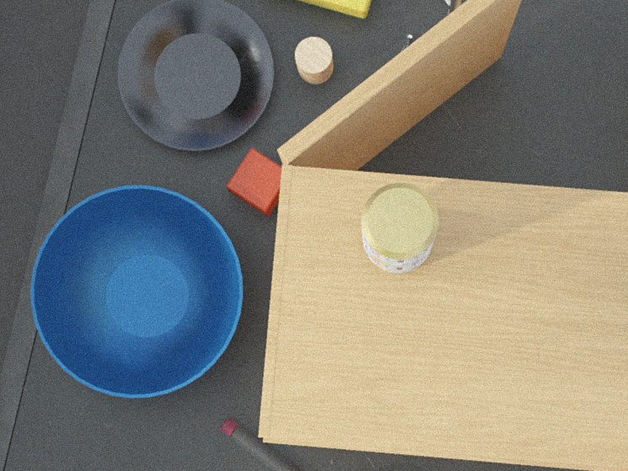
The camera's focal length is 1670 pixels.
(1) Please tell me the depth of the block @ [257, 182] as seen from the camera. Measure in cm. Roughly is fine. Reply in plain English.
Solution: The camera is 157 centimetres from the block @ [257, 182].
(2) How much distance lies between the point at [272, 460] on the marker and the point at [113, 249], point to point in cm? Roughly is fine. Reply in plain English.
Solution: roughly 25 centimetres
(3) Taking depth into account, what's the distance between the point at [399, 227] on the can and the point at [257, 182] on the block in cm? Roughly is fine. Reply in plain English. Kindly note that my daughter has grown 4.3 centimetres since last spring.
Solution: That's roughly 44 centimetres.
